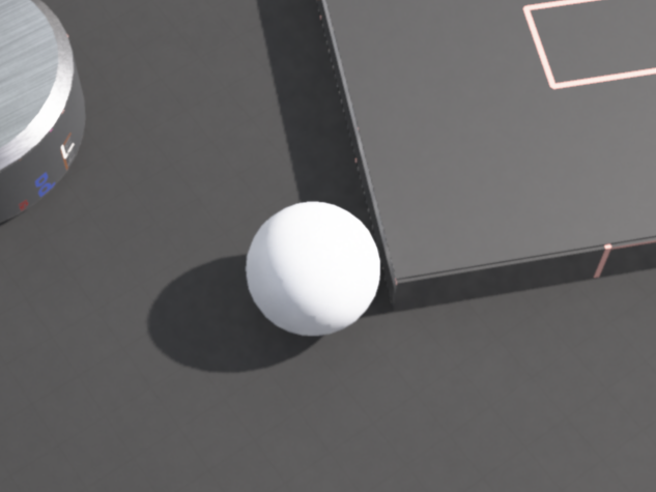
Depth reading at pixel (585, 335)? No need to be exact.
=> The distance between the lens and pixel (585, 335) is 40 cm.
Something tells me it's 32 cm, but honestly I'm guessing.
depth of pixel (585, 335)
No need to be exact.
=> Pixel (585, 335) sits 40 cm from the camera.
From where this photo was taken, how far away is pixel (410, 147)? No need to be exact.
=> The distance between the lens and pixel (410, 147) is 41 cm.
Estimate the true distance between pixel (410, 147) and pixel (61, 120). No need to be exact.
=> From pixel (410, 147) to pixel (61, 120) it is 11 cm.
